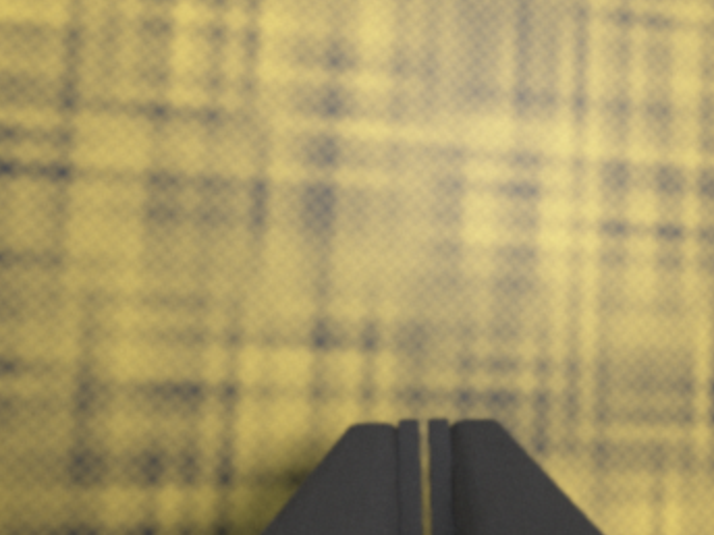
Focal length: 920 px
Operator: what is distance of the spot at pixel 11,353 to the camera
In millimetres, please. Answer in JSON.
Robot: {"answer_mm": 116}
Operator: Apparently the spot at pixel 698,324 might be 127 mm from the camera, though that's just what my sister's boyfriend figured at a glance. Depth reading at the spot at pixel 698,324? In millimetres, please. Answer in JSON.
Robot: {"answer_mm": 130}
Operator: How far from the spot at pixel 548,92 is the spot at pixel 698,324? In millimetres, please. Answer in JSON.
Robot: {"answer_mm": 40}
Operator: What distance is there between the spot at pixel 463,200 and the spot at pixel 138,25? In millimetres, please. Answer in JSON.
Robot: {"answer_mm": 49}
